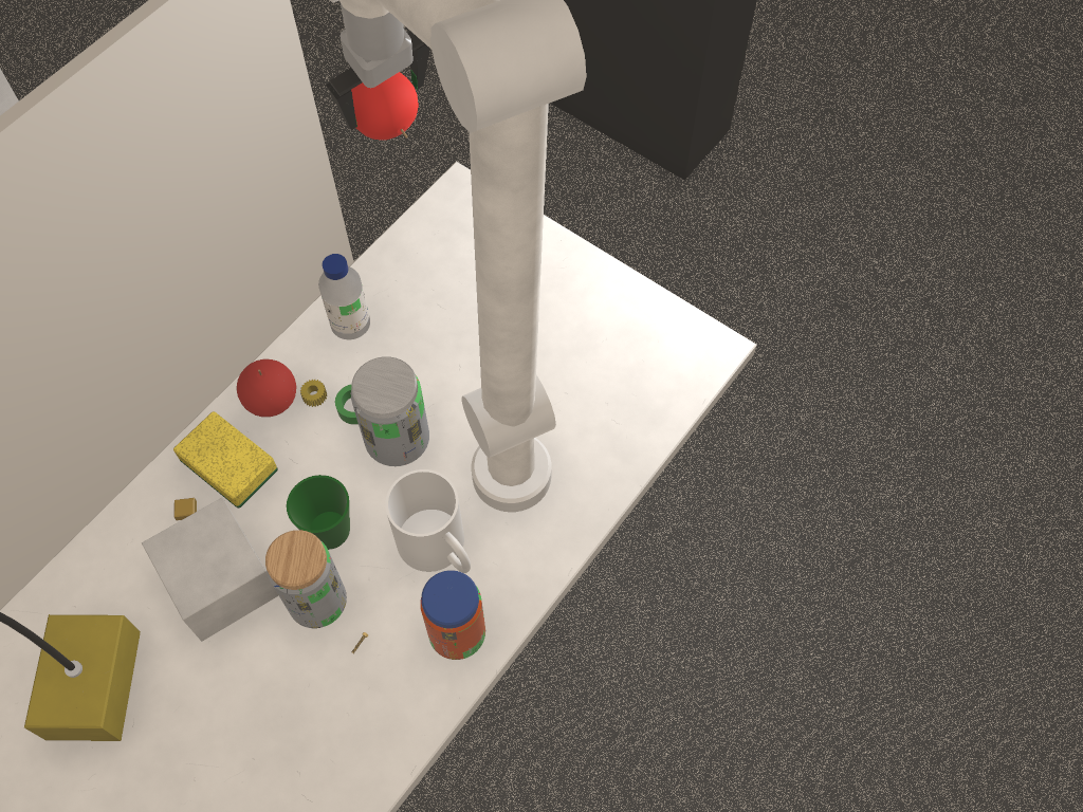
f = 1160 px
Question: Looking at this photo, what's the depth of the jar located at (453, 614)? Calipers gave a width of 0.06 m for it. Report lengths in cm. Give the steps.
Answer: Physical size ≈ 6.0 cm (given)
Edges: (424, 620), (482, 609)
Size in pixels = sqrt((482 - 424)^2 + (620 - 609)^2) = 59 px
Distance from the camera = focal length * physical size / size in pixels = 1160 * 6.0 / 59 = 118.0 cm
